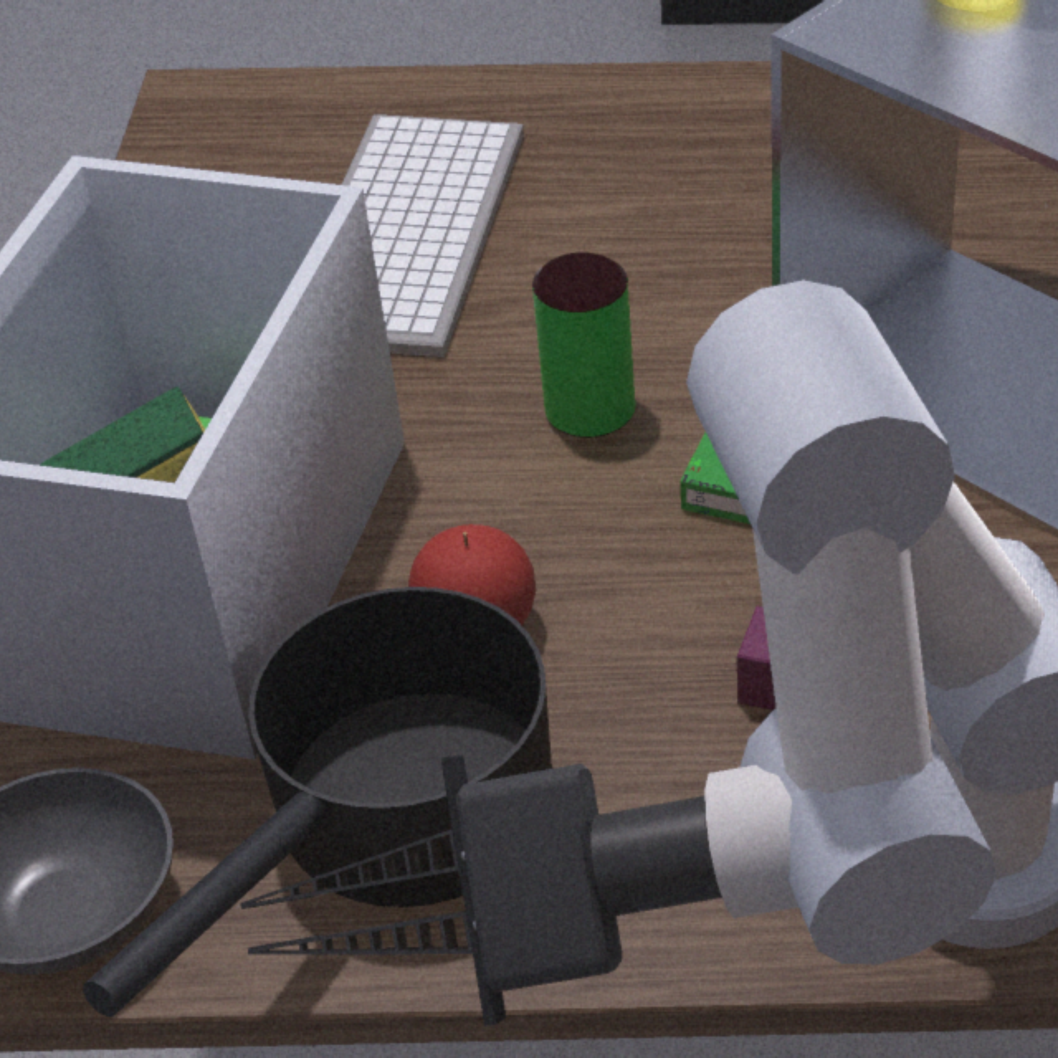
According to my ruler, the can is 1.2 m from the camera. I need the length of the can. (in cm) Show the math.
Distance from the camera ≈ 120.0 cm (your figure)
Endpoints: (577, 253), (591, 437)
Span in the image = √((591 − 577)² + (437 − 253)²) = 185 px
Focal length ≈ 2110 px
True span = distance from the camera × span in the image / focal length = 120.0 × 185 / 2110 = 10.5 cm
